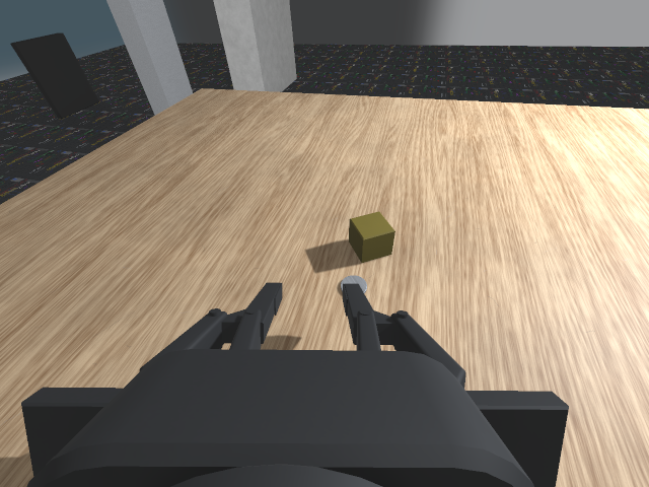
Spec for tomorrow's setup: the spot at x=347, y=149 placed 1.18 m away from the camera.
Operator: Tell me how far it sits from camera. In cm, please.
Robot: 35.9
